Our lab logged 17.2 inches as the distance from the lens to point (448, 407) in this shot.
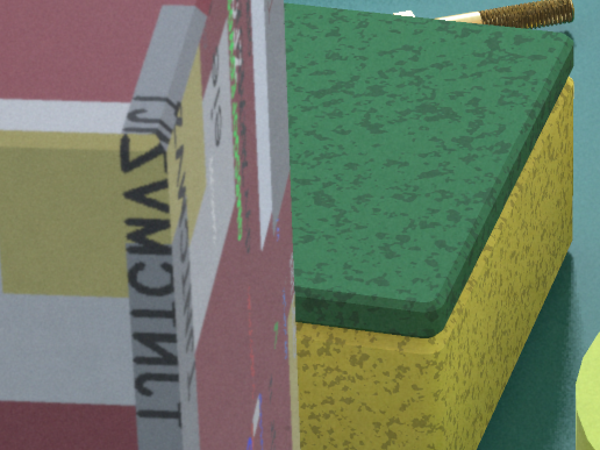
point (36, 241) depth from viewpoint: 7.8 inches.
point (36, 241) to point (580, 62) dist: 13.6 inches.
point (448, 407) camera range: 17.2 inches.
